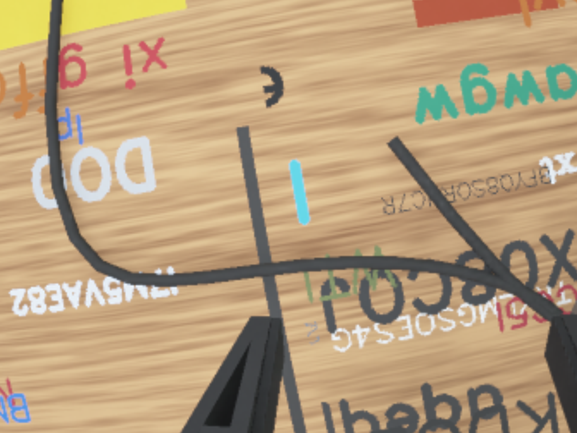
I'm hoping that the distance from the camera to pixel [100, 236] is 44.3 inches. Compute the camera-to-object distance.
Close to 8 inches.
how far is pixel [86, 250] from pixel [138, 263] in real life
Around 0.7 inches, point to point.
